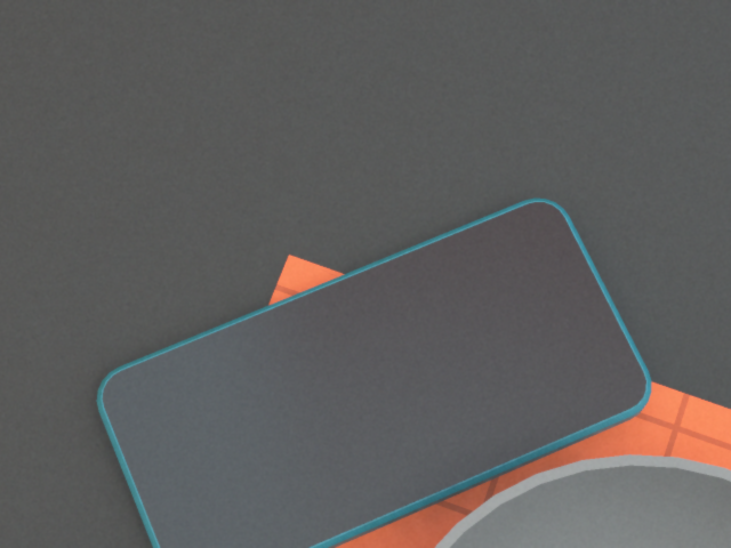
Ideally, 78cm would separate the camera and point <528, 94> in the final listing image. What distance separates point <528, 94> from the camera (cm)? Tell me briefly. Point <528, 94> sits about 57cm away.
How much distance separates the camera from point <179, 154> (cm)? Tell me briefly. Somewhere near 56cm.
